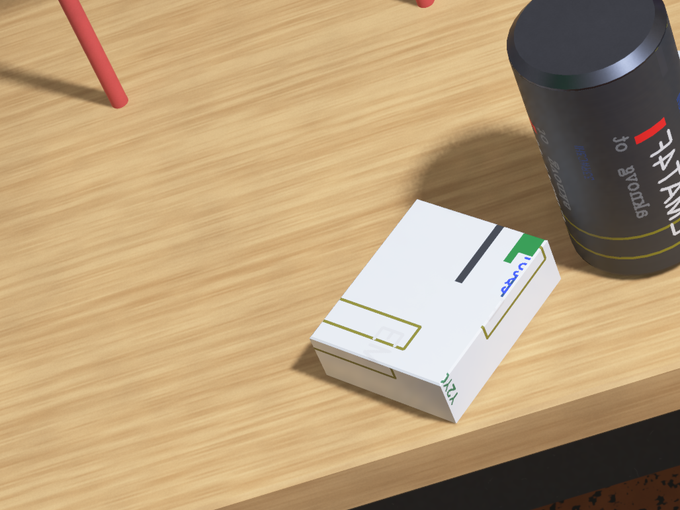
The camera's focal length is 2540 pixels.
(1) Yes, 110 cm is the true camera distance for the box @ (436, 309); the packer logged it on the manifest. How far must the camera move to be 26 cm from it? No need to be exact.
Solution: 84 cm
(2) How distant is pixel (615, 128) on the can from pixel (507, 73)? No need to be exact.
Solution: 19 cm
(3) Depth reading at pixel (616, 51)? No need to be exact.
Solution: 103 cm
